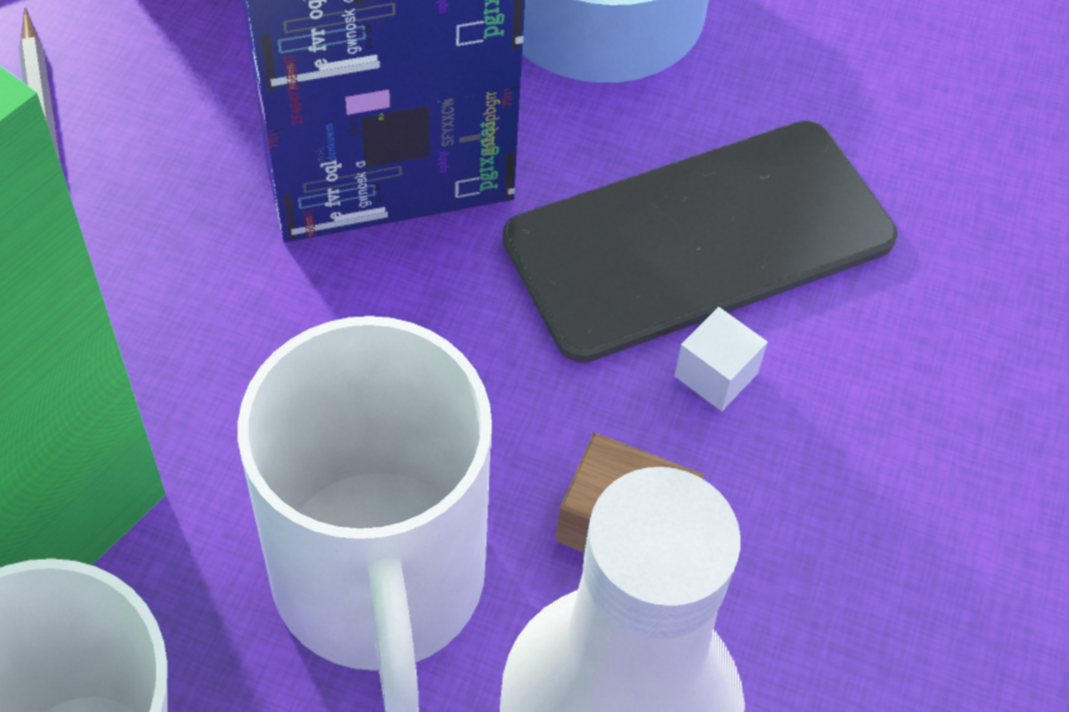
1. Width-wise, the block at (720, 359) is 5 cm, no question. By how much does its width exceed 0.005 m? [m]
It works out to 0.045 m.
